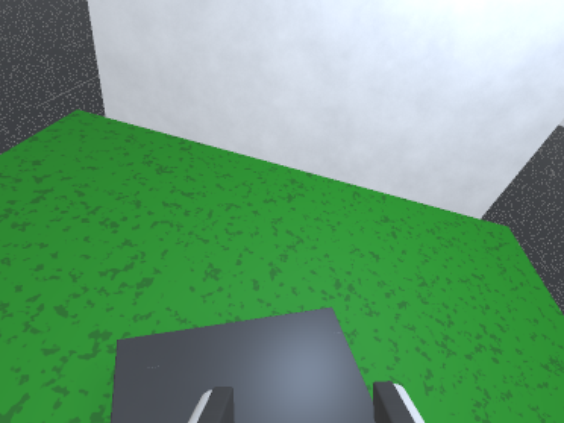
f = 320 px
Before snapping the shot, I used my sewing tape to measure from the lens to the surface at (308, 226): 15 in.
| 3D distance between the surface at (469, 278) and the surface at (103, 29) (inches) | 23 |
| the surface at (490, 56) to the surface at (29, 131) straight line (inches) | 61 |
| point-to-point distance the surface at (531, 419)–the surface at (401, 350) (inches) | 5 |
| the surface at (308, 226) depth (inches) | 15 |
